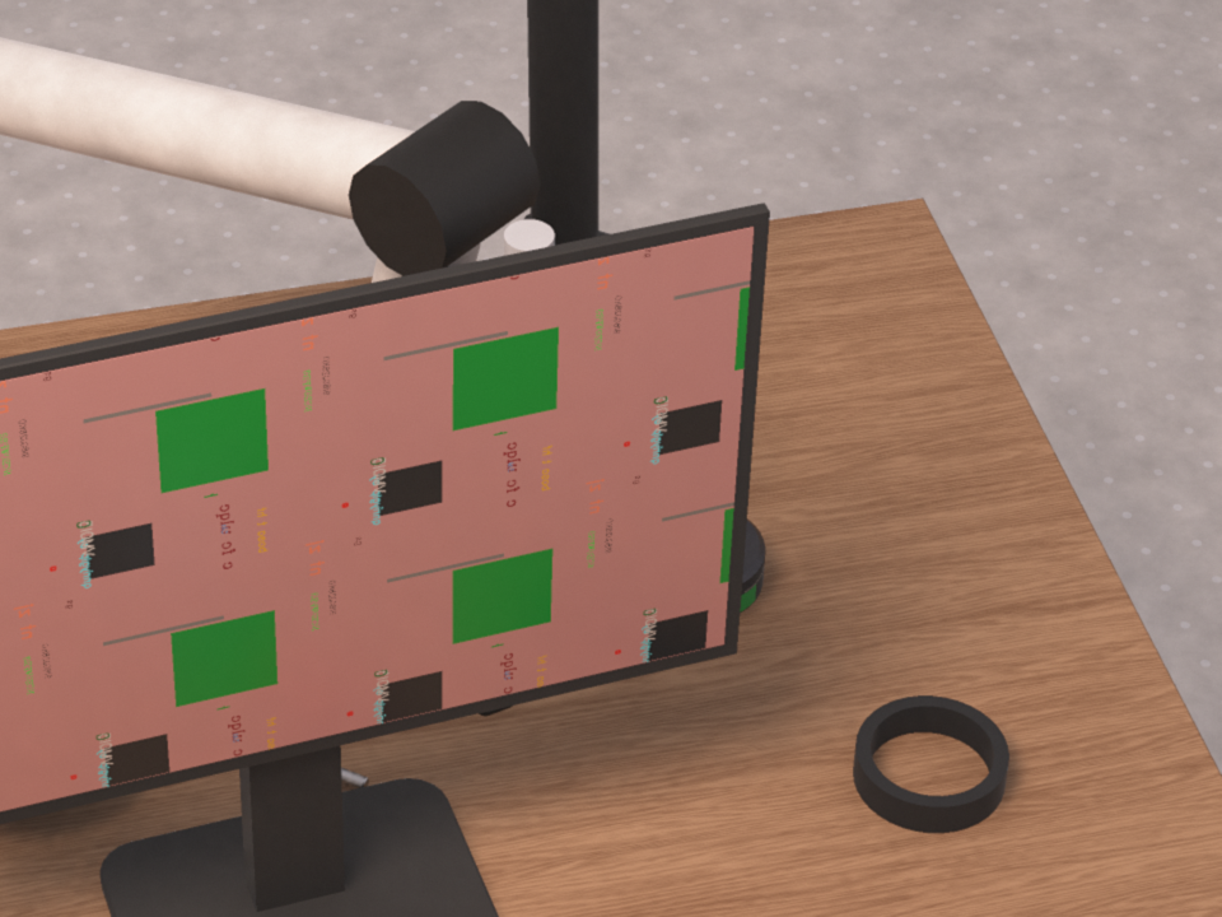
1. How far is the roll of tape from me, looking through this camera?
7.4 feet
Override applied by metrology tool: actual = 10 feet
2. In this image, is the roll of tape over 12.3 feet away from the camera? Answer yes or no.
no
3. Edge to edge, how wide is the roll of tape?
0.4 feet
